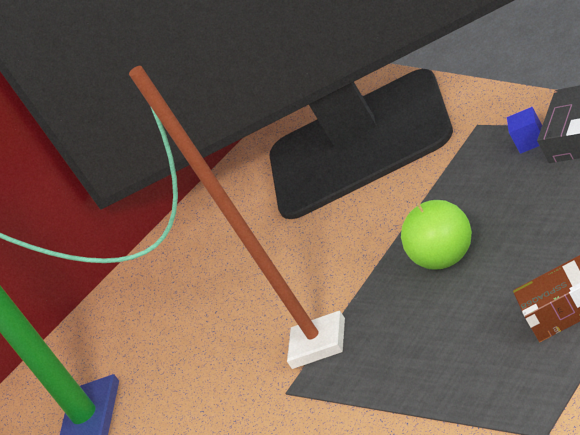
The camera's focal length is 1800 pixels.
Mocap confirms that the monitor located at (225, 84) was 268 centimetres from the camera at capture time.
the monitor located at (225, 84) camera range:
268 centimetres
